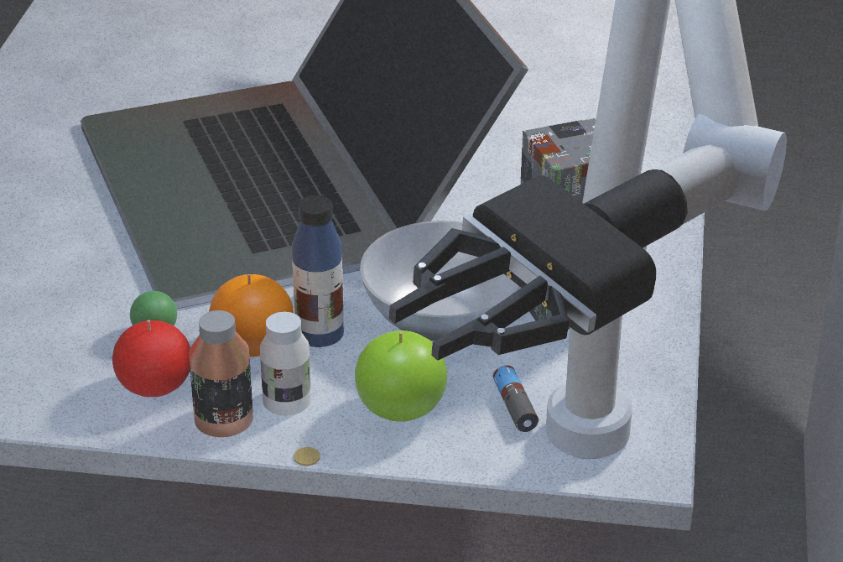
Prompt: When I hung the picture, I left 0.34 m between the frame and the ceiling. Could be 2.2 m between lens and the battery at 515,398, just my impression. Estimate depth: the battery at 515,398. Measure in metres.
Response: 1.63 m.

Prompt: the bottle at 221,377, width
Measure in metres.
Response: That'd be about 0.05 m.

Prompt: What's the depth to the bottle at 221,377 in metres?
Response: 1.57 m, roughly.

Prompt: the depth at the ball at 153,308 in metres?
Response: It's 1.69 m away.

